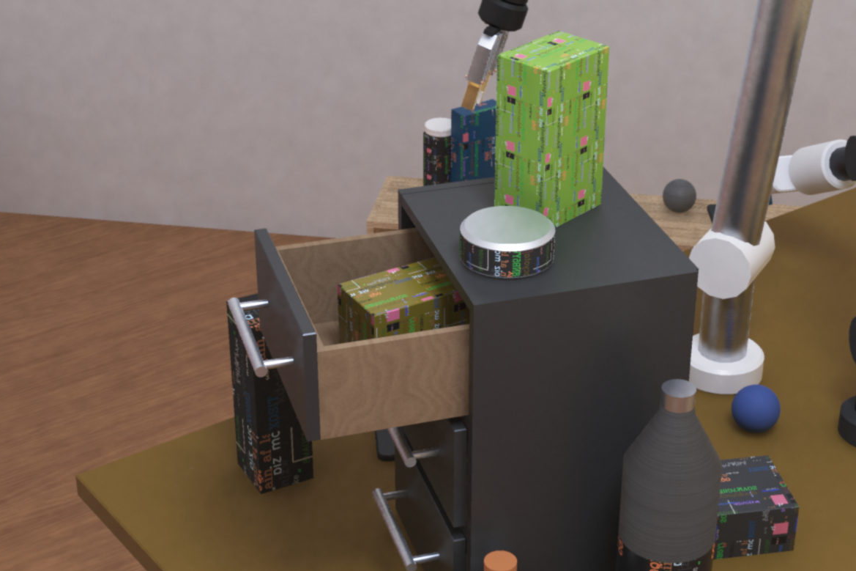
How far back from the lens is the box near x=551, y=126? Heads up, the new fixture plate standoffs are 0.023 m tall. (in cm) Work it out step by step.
Real span: about 17.0 cm
Endpoints: (544, 215), (554, 32)
Span in the image = sqrt((554 - 544)^2 + (215 - 32)^2) = 183 px
Focal length: about 1650 px
Distance = focal length * real span / span in the image = 1650 * 17.0 / 183 = 153.3 cm
